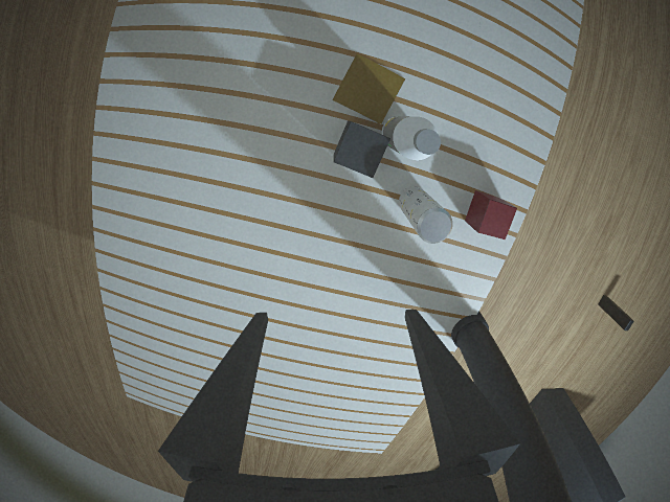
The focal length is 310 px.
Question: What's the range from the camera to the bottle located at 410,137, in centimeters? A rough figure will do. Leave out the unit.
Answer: 35

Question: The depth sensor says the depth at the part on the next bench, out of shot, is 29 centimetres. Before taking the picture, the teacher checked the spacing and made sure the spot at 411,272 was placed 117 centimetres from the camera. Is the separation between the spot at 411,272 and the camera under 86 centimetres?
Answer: no

